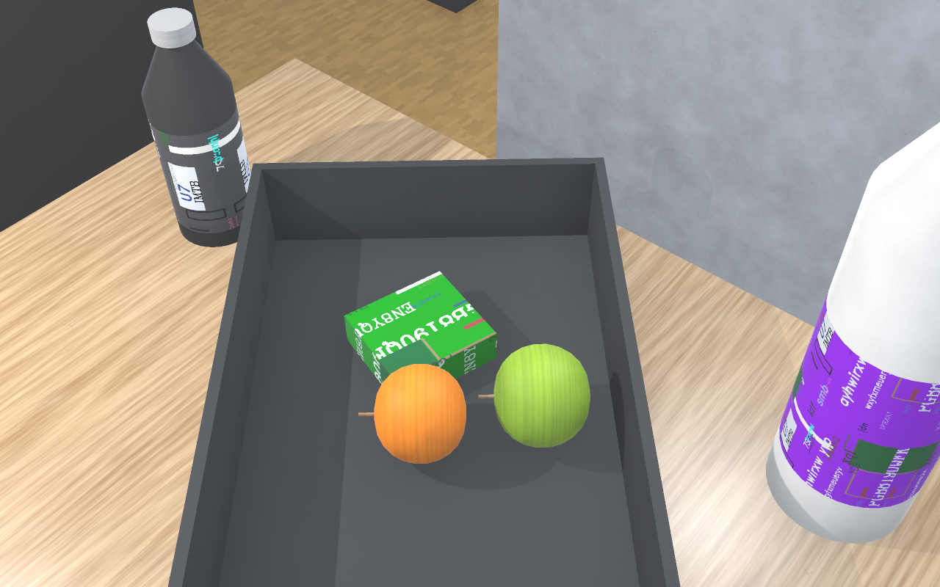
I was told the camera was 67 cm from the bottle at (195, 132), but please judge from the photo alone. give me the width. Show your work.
Depth: about 72.8 cm
Edges: (153, 137), (239, 116)
Size in pixels = sqrt((239 - 153)^2 + (137 - 116)^2) = 89 px
Focal length: about 1010 px
Actual size = depth * size in pixels / focal length = 72.8 * 89 / 1010 = 6.4 cm
